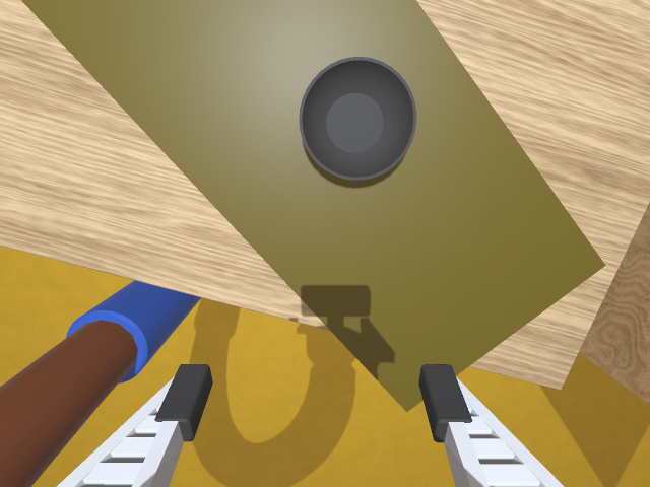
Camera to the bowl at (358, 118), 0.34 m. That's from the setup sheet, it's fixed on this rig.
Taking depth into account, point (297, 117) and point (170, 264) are 0.19 m apart.
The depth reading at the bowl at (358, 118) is 0.34 m.
